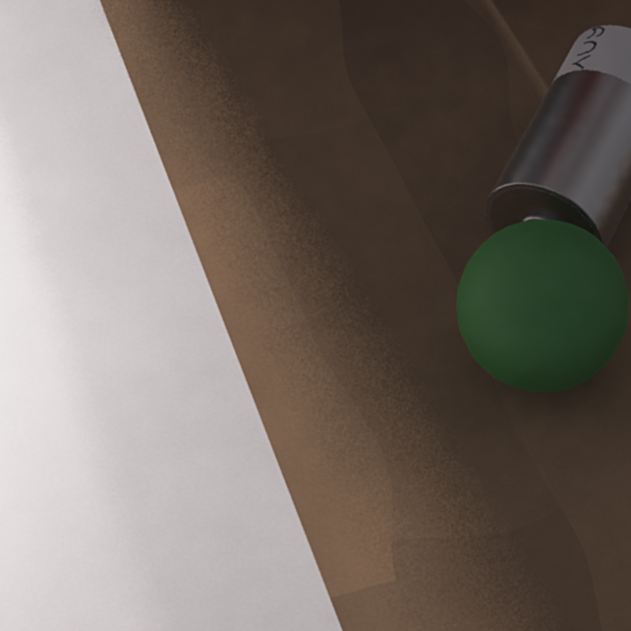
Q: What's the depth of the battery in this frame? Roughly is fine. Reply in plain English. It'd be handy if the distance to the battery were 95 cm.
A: The camera is separated from the battery by 58 cm.
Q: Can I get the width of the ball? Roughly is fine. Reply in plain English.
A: The width across the ball works out to 4 cm.
